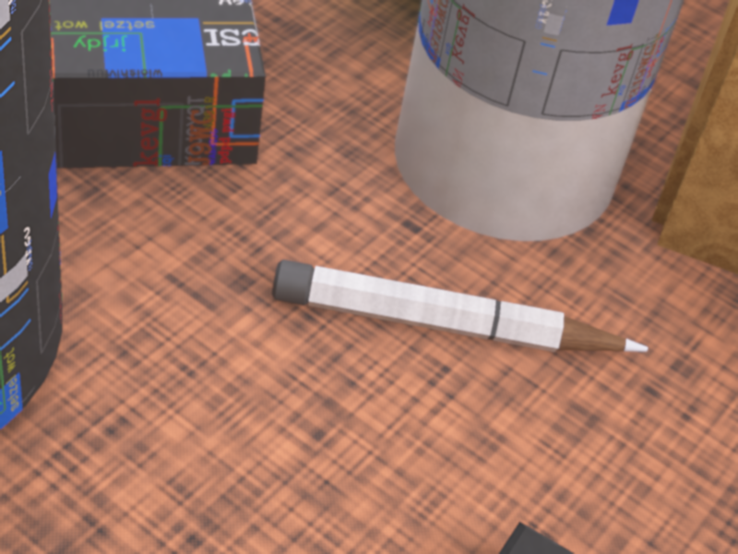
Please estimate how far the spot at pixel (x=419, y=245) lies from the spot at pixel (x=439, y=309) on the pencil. 30 mm
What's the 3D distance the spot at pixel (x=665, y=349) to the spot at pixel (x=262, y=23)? 151 mm
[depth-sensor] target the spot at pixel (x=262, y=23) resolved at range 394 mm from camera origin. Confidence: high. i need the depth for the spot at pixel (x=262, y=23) 394 mm
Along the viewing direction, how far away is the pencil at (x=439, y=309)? 316 mm
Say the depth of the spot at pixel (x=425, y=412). 306 mm
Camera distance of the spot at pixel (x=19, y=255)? 254 mm
